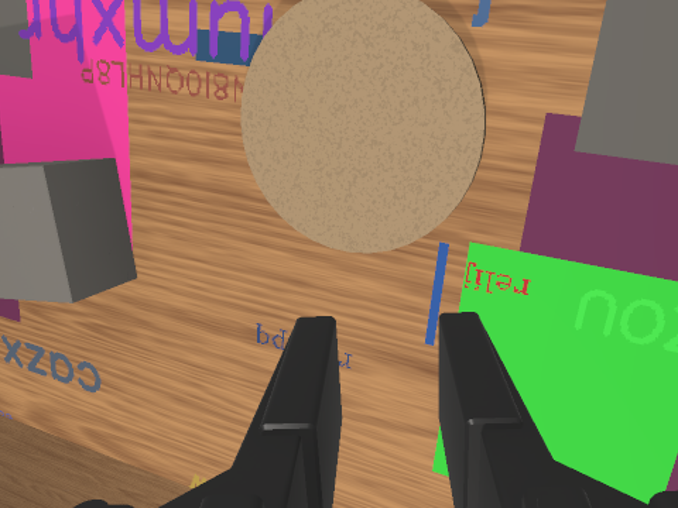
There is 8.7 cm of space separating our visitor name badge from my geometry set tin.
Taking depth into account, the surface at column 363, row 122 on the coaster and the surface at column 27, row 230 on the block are 13.9 cm apart.
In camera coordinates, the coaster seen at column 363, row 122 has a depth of 18.4 cm.
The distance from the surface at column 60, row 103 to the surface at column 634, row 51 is 22.7 cm.
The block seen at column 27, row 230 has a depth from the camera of 21.7 cm.
